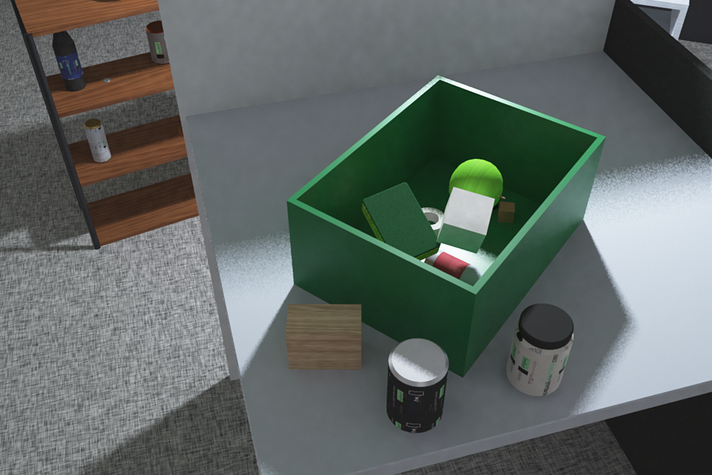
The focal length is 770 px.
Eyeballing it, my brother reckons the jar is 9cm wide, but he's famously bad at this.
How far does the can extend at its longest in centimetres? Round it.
Approximately 13cm.
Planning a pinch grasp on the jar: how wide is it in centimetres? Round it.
Approximately 7cm.
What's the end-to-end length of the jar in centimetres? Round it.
Approximately 13cm.
